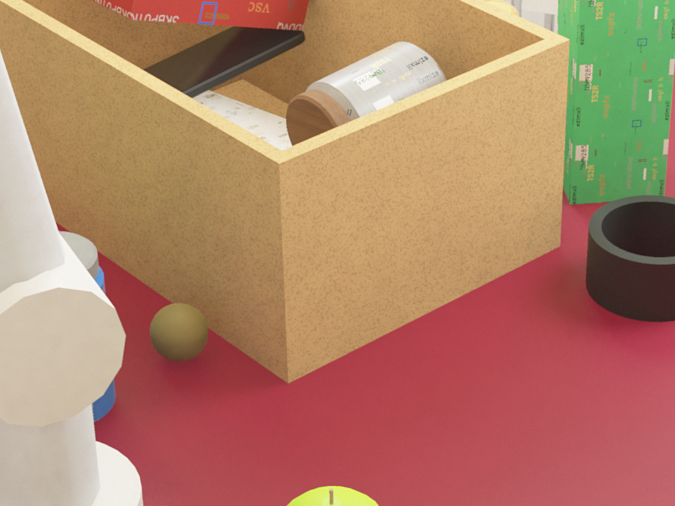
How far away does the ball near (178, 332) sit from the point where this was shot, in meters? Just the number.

1.35

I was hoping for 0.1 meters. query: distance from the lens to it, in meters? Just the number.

1.35

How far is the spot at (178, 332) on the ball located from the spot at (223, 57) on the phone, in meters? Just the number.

0.29

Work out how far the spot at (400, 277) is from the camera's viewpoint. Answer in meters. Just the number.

1.38

